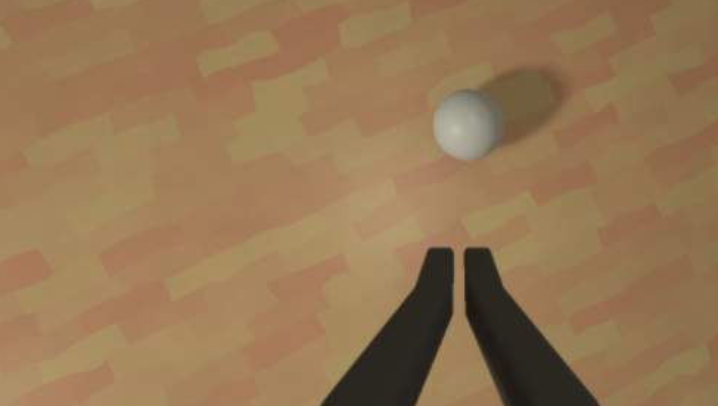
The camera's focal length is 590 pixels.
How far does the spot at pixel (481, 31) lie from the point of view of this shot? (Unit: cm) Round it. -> roughly 50 cm
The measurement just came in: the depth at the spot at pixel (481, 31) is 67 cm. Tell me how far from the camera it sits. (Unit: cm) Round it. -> 67 cm
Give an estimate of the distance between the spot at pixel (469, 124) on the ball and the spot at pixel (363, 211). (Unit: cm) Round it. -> roughly 15 cm
